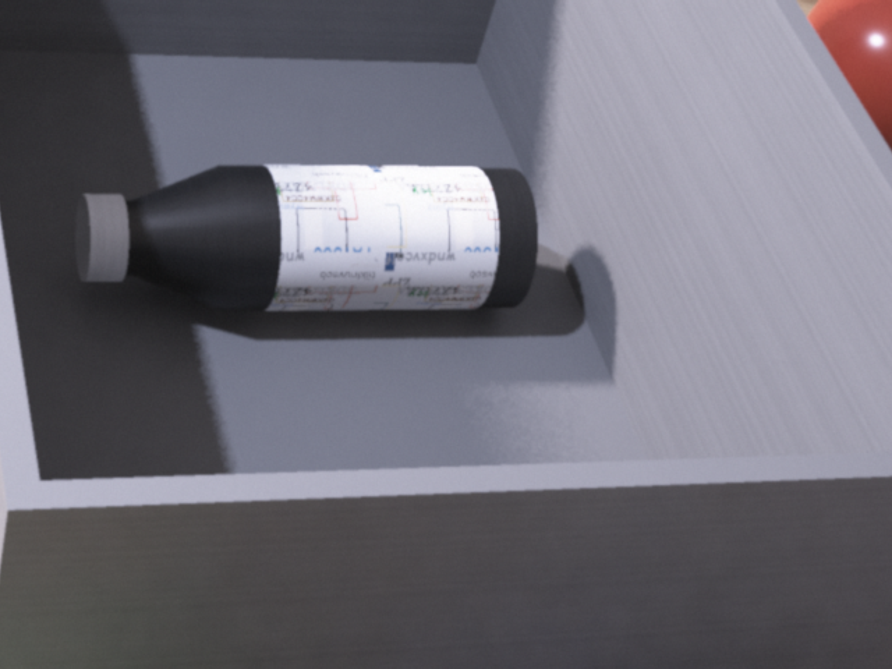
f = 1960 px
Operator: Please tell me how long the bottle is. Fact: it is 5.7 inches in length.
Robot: The span of the bottle along its longest direction is 5.7 inches.
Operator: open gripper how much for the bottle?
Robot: The width of the bottle is 1.8 inches.
